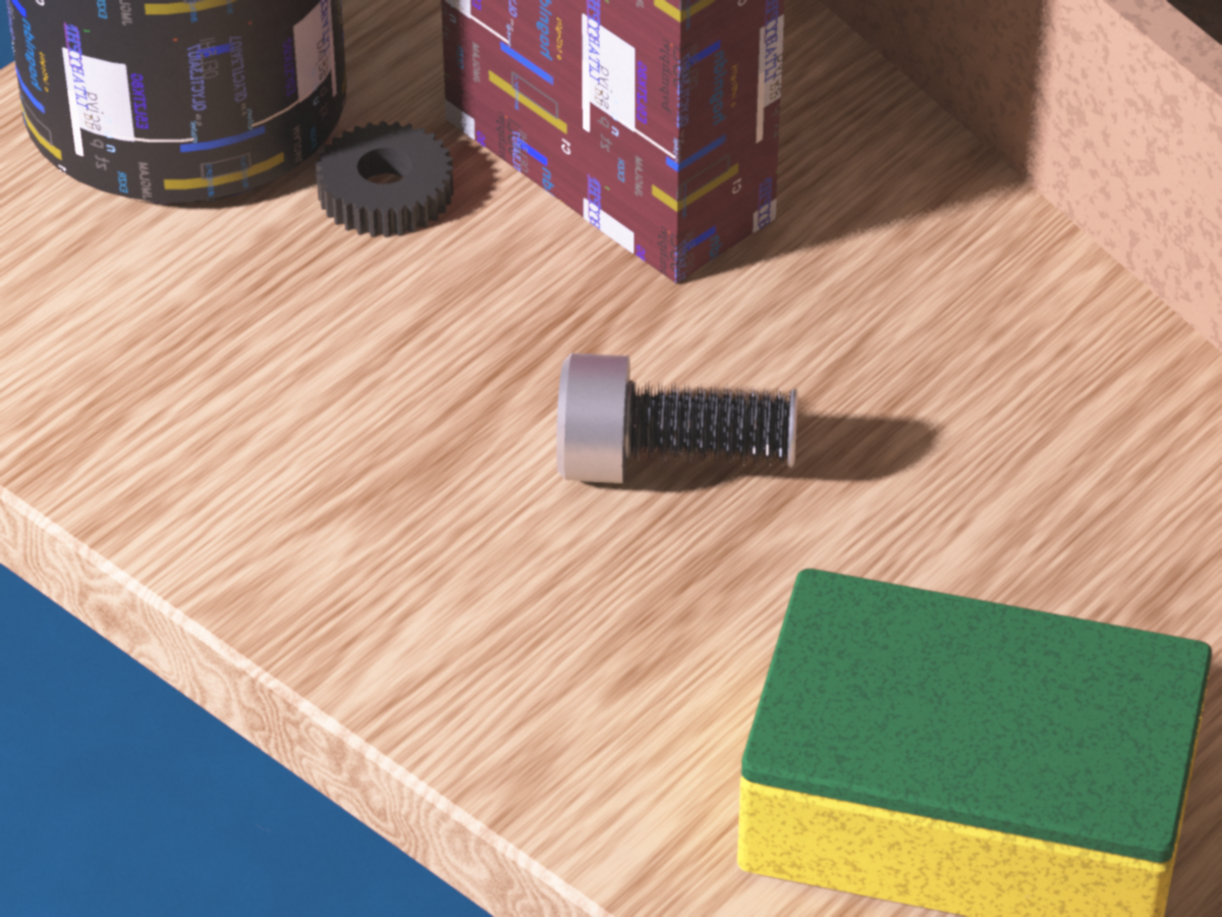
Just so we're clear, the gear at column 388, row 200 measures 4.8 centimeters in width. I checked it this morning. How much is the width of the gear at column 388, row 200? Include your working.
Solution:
Actual size = 4.8 cm, as given
There's nothing to calculate: the width is 4.8 cm.
